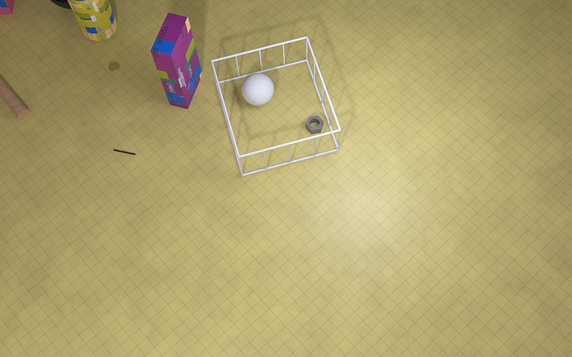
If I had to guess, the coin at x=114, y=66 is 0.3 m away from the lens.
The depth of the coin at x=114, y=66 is 1.5 m.
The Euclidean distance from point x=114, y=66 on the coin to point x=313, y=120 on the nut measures 0.4 m.
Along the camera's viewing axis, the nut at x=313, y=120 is 1.4 m out.
